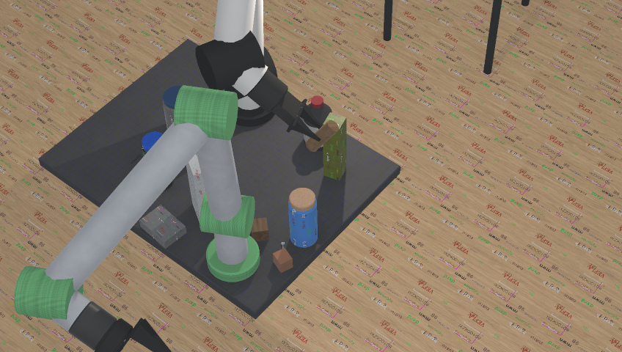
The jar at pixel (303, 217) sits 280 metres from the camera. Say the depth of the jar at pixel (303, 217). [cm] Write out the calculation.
280 metres can't be right, so I'll go by the picture.
Real size ≈ 6.2 cm
Endpoints: (289, 218), (317, 217)
Size in pixels = sqrt((317 - 289)^2 + (218 - 217)^2) = 28 px
Focal length ≈ 1130 px
Depth = focal length * real size / size in pixels = 1130 * 6.2 / 28 = 250.2 cm
